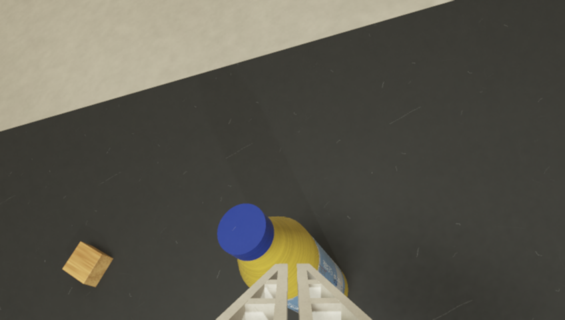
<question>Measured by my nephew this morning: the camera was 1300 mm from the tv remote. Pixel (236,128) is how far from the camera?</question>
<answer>~482 mm</answer>
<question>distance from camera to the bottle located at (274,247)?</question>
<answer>~216 mm</answer>
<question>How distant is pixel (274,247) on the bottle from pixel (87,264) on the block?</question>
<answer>~317 mm</answer>
